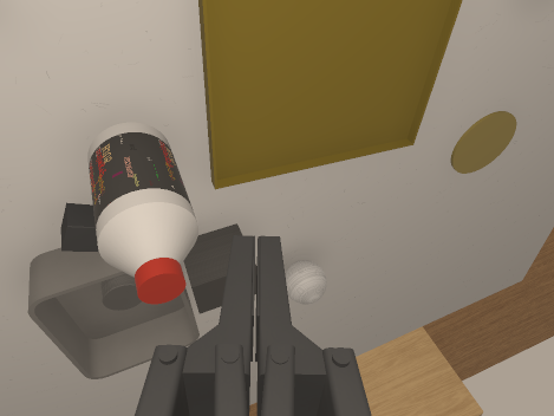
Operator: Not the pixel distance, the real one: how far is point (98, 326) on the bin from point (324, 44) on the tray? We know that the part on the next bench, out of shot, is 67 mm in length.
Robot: 400 mm
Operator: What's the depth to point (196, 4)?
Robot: 287 mm
